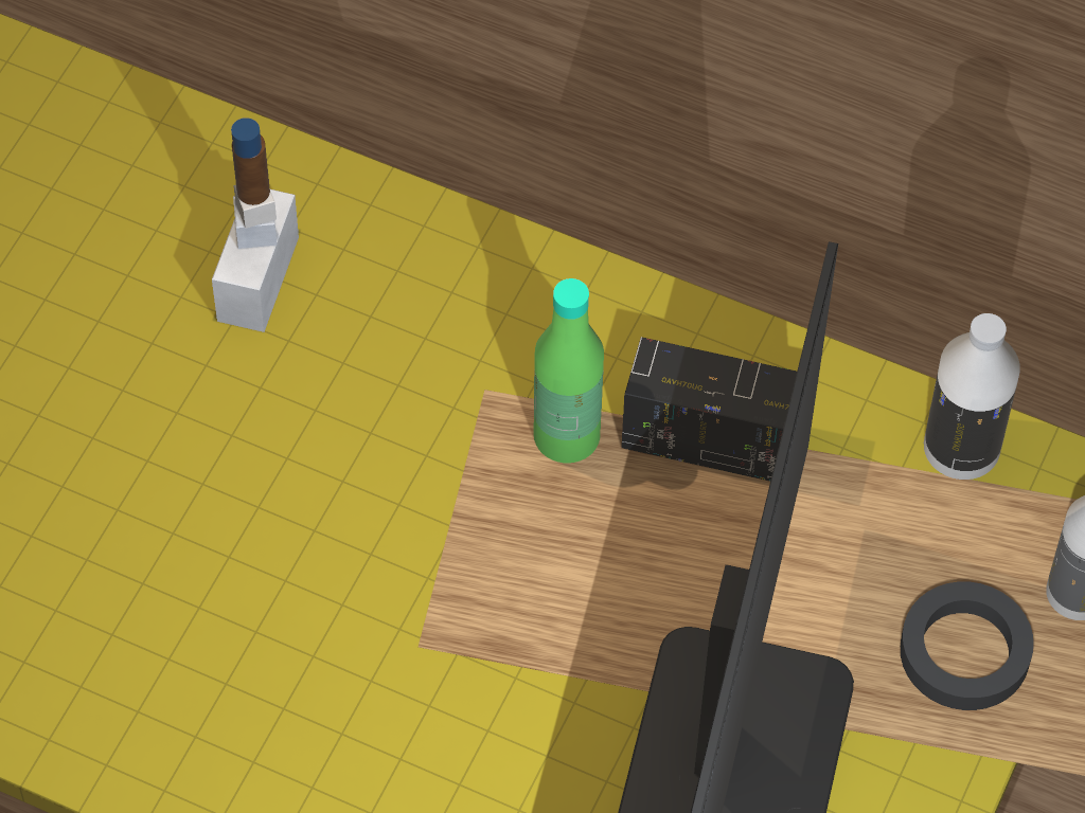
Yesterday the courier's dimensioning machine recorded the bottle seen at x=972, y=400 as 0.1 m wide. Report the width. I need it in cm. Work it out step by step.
Real span = 10.0 cm (from the question)
No estimate is needed, so the answer is 10.0 cm.
